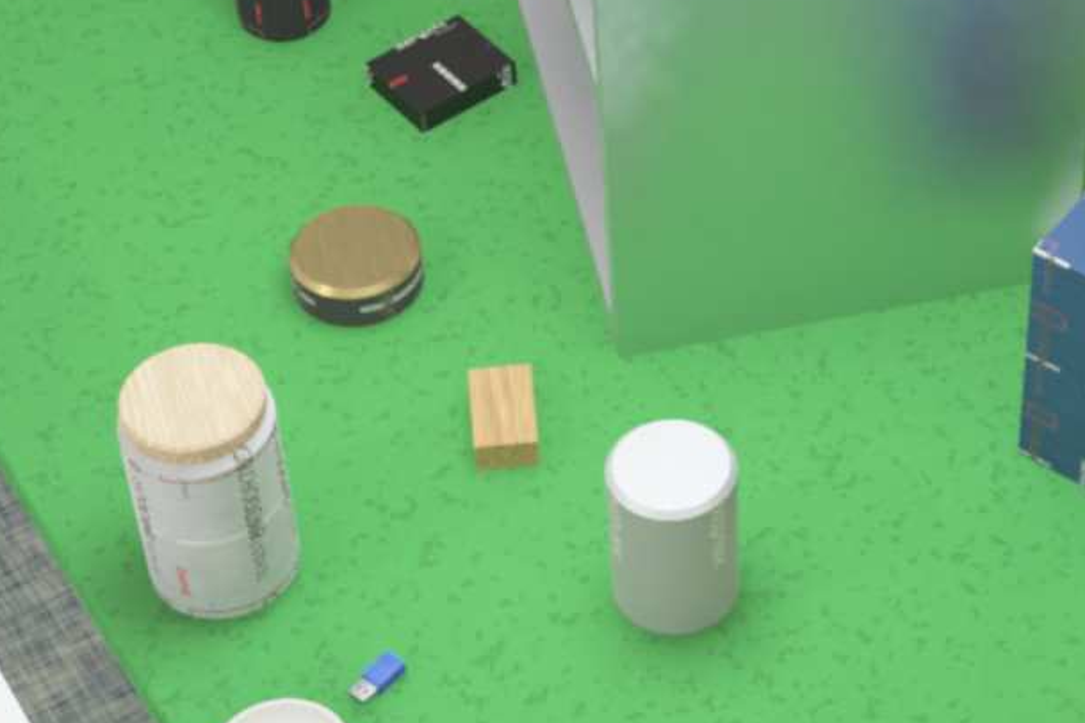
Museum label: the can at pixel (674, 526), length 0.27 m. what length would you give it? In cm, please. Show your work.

Physical size = 27.0 cm (as stated)
No estimate is needed, so the answer is 27.0 cm.
